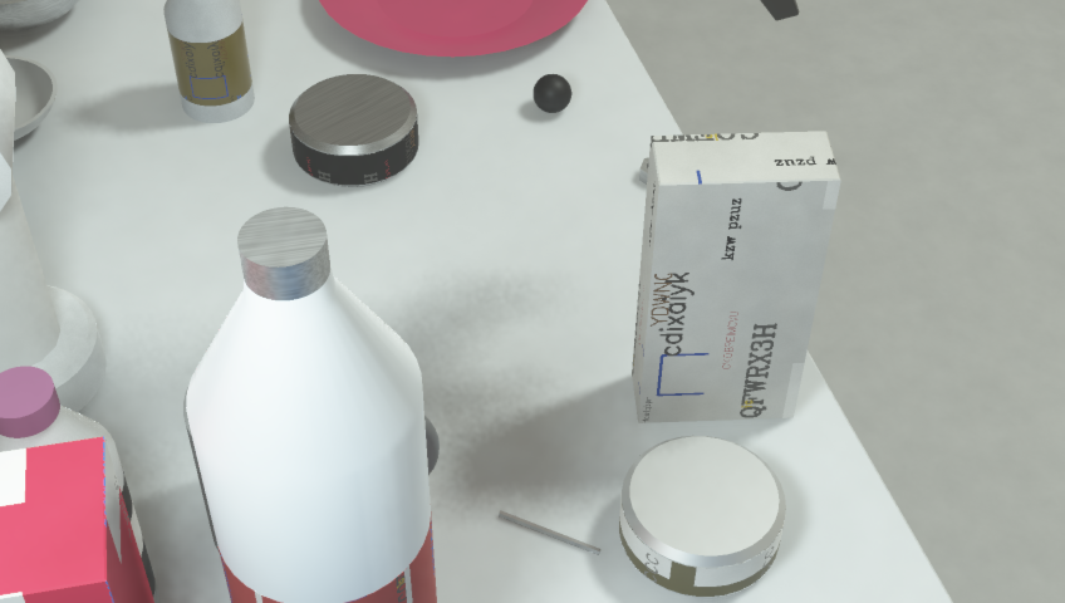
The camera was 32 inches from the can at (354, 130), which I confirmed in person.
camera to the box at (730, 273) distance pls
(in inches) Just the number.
25.2
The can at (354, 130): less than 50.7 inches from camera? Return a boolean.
true
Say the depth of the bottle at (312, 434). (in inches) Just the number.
17.2
